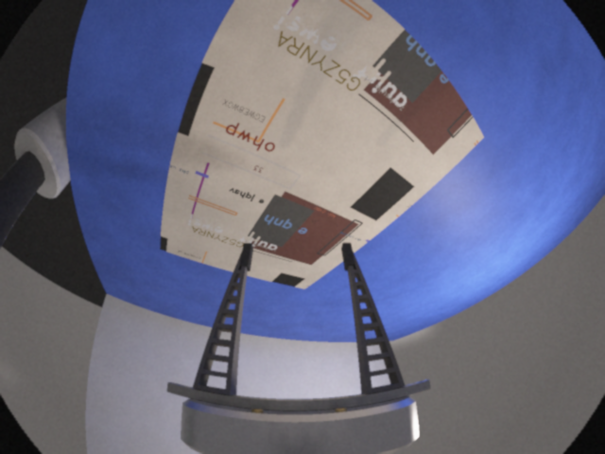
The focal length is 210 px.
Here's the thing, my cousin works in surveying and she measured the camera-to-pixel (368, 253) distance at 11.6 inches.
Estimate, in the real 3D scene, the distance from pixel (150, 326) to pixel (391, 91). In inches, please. 29
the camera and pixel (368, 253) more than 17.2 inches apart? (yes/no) no
